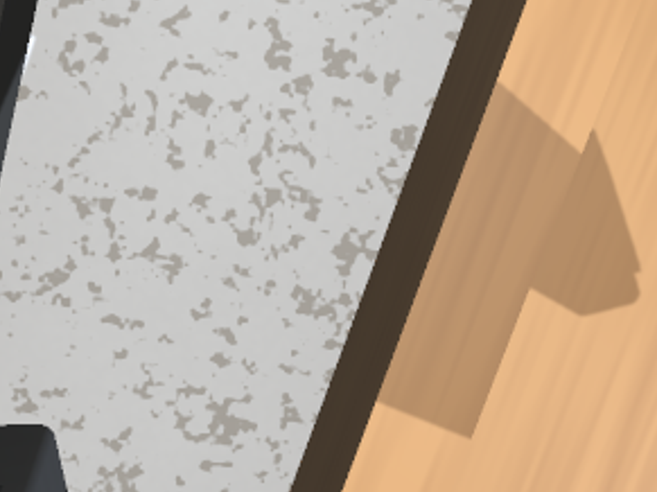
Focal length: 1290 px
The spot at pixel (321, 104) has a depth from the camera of 4 in.
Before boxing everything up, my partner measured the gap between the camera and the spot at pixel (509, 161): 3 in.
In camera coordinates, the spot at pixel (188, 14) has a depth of 4 in.
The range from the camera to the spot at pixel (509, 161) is 3 in.
